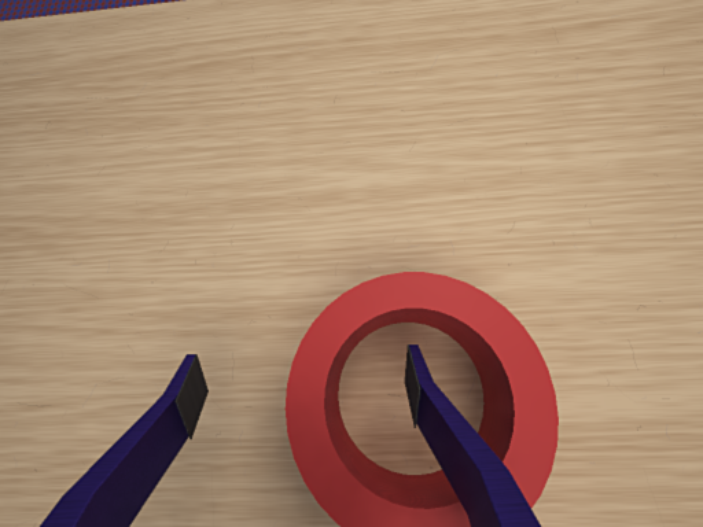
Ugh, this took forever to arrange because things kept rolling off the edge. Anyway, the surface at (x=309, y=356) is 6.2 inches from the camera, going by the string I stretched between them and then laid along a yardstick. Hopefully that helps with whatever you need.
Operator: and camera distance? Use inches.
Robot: 6.2
